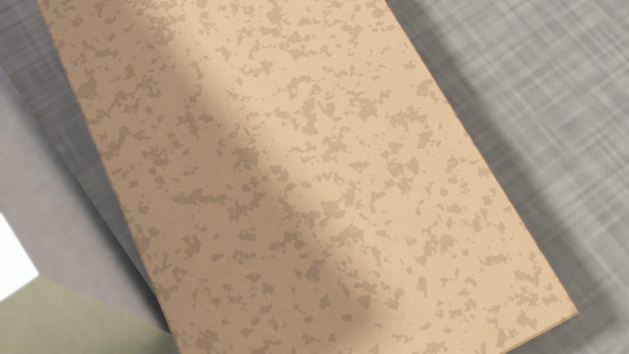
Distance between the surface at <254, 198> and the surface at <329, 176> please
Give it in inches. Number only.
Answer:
0.9
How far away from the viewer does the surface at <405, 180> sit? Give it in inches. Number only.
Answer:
7.8
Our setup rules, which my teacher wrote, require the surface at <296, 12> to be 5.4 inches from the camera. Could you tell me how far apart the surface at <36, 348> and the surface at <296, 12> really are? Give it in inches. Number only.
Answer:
5.3
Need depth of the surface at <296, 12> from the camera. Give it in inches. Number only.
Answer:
8.5
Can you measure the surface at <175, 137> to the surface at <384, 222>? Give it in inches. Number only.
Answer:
2.8
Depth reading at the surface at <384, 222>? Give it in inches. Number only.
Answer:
7.6
